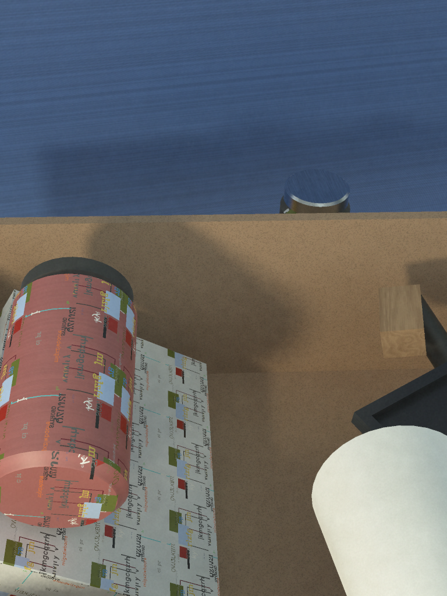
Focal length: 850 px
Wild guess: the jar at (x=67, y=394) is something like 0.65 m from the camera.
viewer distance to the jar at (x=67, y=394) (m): 0.47
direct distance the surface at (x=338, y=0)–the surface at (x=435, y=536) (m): 0.58
